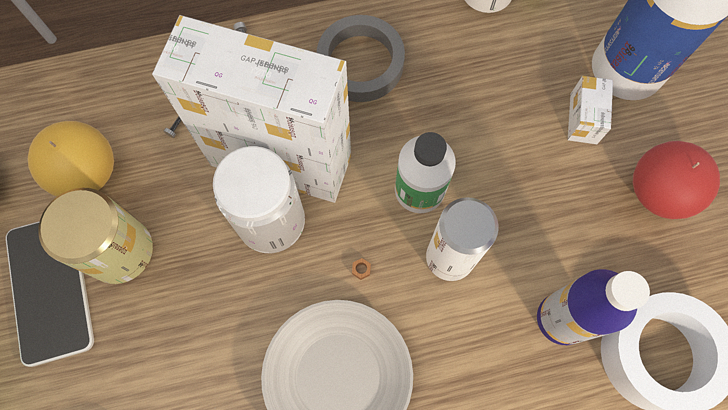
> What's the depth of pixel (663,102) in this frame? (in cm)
74.3 cm.
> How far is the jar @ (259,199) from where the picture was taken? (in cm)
56.6 cm.
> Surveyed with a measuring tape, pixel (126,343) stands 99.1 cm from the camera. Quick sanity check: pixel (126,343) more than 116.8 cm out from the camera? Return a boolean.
False
